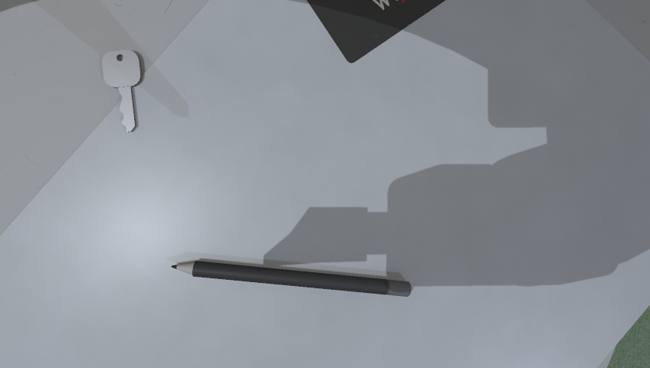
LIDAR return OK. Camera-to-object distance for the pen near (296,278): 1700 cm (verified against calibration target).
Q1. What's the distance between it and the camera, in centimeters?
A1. That 1700 cm doesn't fit this picture. I'd estimate 23.5 cm.

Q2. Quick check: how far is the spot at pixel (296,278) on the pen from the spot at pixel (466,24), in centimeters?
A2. about 18.7 cm

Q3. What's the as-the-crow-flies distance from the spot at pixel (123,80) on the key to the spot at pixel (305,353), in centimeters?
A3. about 19.6 cm

